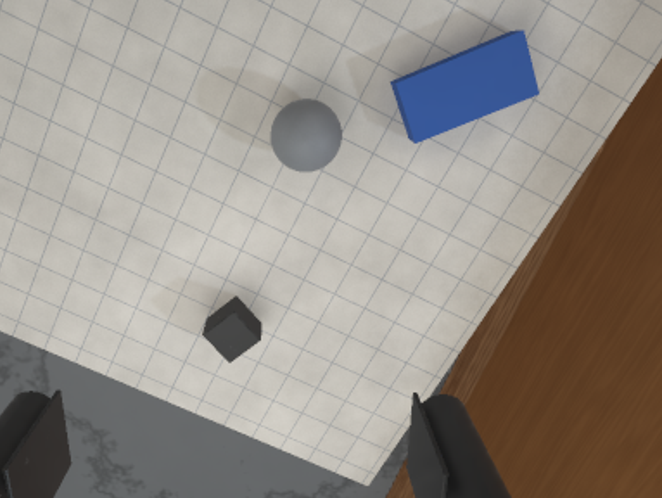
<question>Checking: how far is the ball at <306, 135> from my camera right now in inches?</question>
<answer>13.5 in</answer>
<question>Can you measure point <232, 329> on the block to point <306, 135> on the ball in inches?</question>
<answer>5.4 in</answer>
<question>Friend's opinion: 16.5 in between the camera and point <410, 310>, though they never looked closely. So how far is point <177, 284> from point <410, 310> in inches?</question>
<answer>6.5 in</answer>
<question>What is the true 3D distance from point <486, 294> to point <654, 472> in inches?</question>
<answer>17 in</answer>
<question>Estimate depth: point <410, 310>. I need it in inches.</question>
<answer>16.9 in</answer>
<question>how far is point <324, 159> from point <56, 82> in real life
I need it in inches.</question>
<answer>6.8 in</answer>
